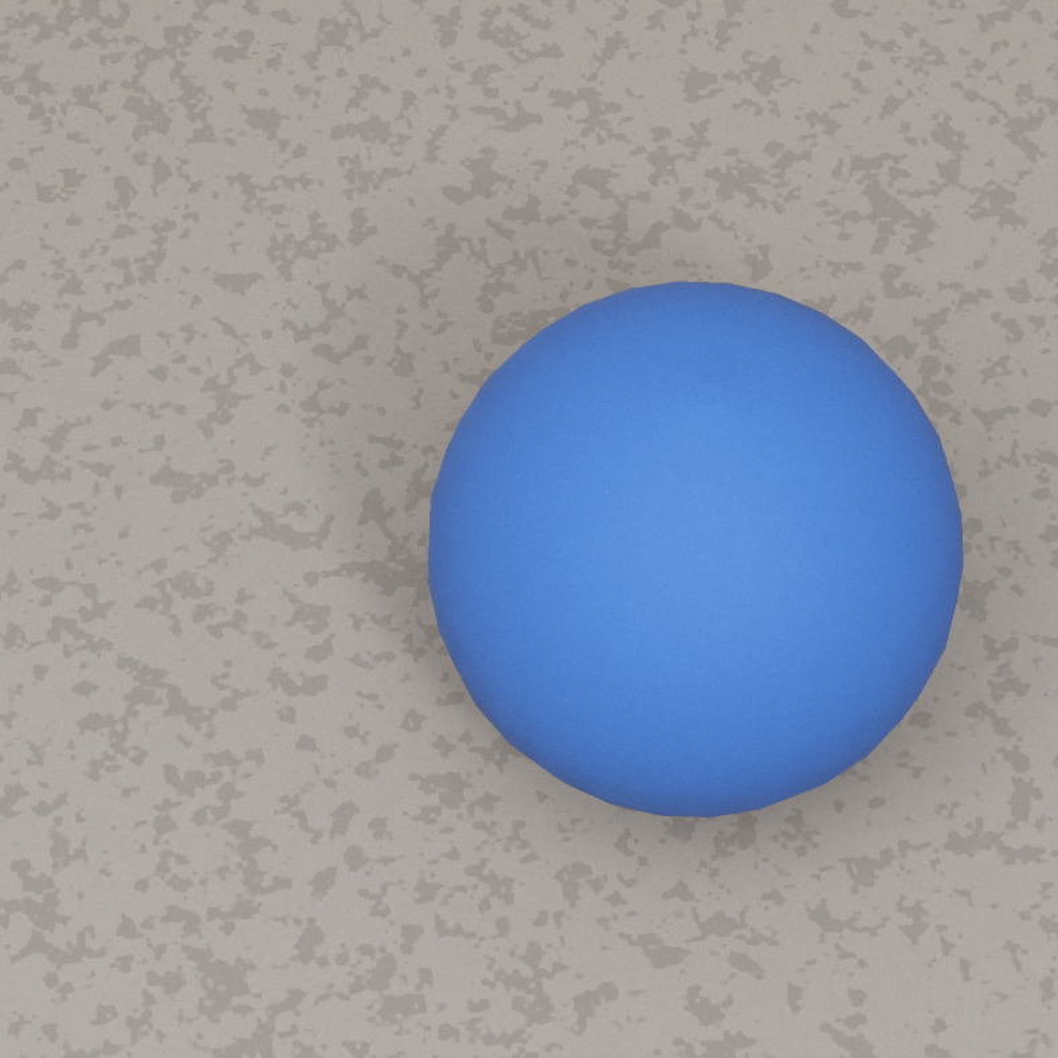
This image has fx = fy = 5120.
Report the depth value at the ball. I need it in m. That's 0.515 metres.
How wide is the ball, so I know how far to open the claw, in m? It measures about 0.055 metres.
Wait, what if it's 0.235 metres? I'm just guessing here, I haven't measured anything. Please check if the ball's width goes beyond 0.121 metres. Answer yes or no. no
